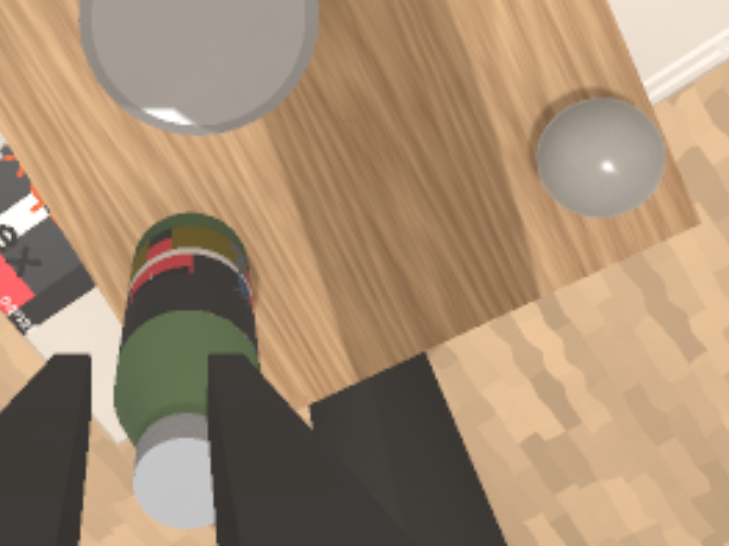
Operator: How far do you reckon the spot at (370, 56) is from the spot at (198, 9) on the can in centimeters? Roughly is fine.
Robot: They're about 14cm apart.
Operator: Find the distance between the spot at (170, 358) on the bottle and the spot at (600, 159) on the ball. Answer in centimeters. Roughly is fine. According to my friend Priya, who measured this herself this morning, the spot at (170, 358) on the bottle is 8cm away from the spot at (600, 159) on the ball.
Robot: No need to estimate: it's 8cm.
